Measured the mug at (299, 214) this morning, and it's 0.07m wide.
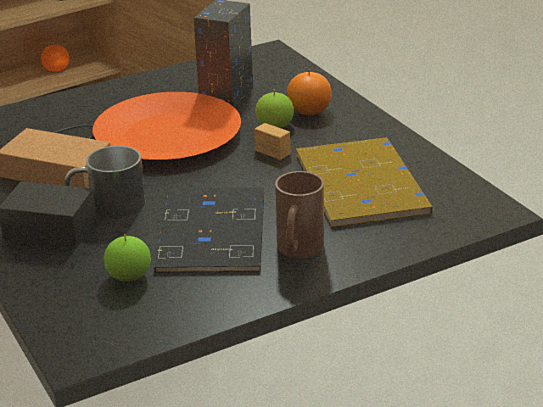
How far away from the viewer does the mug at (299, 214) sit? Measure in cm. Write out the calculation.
Real size ≈ 7.0 cm (your figure)
Endpoints: (276, 214), (323, 214)
Size in the image = 323 - 276 = 47 px
Focal length ≈ 1110 px
Distance = focal length × real size / size in the image = 1110 × 7.0 / 47 = 165.3 cm
